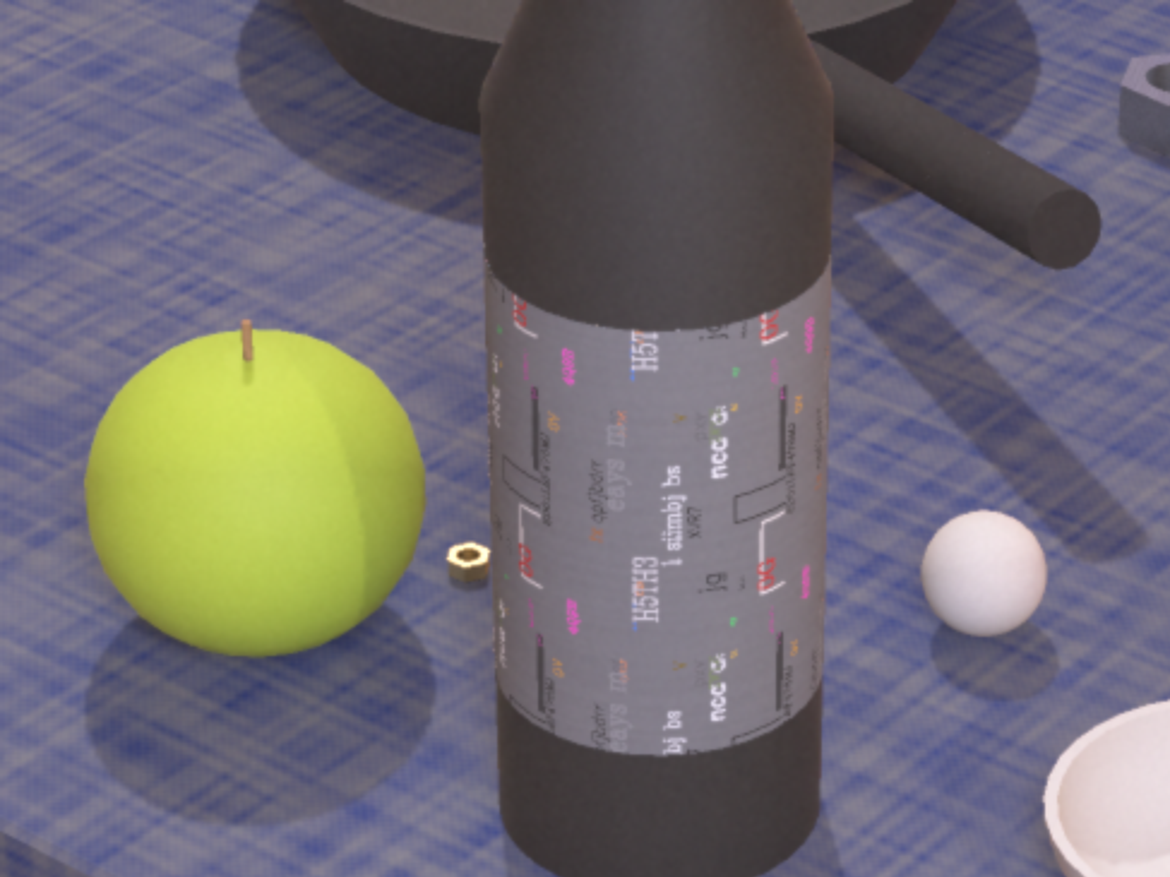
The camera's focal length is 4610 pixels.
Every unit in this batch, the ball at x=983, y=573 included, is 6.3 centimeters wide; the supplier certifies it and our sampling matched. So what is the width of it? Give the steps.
True size = 6.3 cm, as given
There's nothing to calculate: the width is 6.3 cm.
